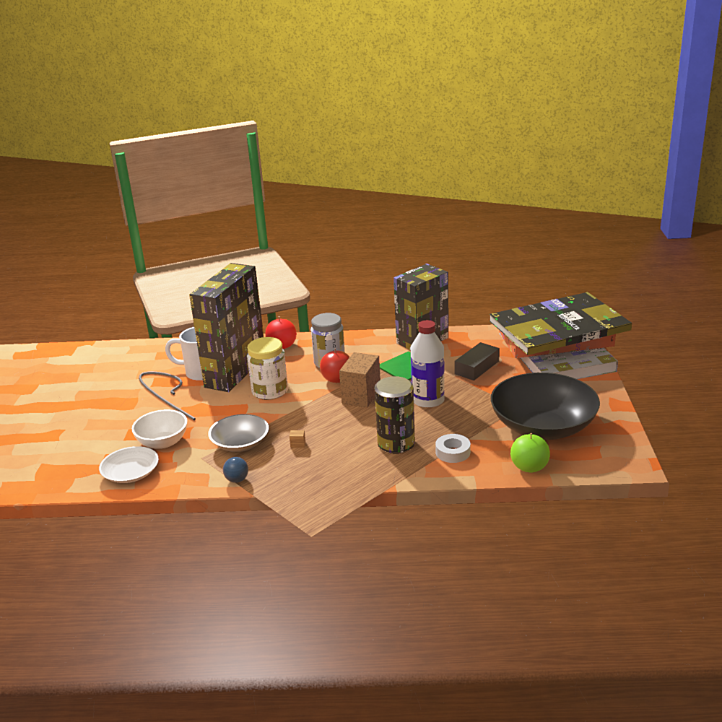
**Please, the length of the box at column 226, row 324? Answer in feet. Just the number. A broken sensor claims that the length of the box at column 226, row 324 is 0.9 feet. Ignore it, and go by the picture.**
0.8

